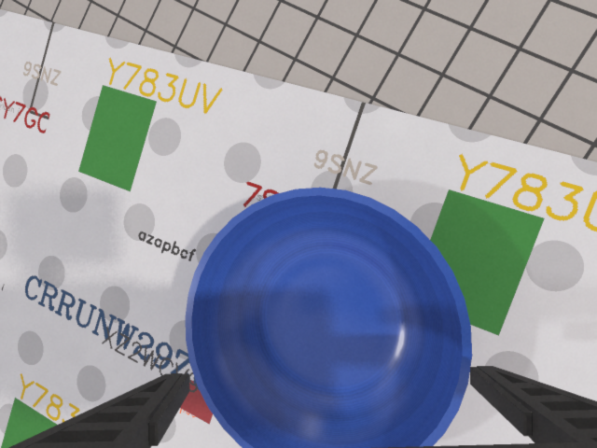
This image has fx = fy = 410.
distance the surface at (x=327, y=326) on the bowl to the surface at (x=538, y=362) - 0.08 meters.
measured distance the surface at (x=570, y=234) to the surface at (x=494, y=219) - 0.026 meters.
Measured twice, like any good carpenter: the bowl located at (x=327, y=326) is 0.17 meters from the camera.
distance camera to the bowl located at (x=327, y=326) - 0.17 meters.
